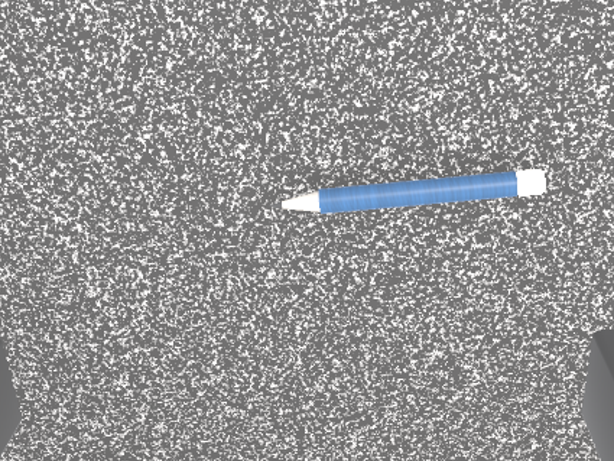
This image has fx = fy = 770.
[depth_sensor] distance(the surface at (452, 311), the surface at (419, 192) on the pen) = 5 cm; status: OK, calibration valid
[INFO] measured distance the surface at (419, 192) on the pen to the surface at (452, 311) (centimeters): 5
